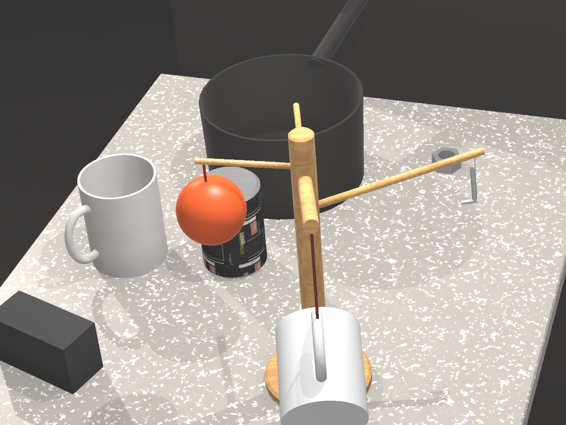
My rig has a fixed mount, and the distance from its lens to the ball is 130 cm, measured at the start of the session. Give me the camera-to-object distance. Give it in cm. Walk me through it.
Depth = 130.0 cm (from the question)
Answer: 130.0 cm
